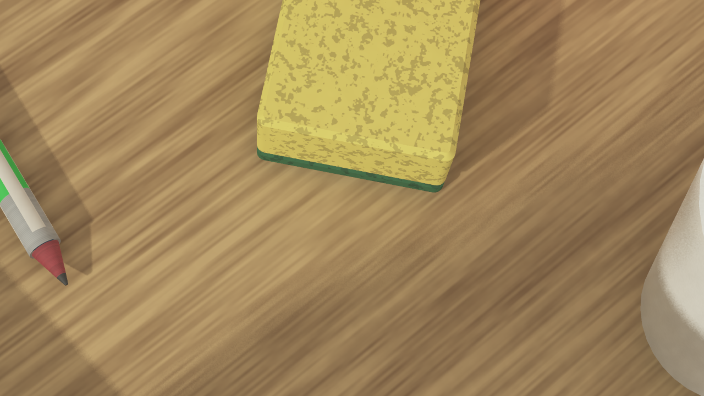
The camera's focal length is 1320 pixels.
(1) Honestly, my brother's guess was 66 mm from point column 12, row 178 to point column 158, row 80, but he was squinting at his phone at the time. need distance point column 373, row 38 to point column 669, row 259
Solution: Roughly 118 mm.
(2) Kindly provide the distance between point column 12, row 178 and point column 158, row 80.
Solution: About 61 mm apart.
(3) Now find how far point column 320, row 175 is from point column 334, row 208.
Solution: It's about 13 mm.
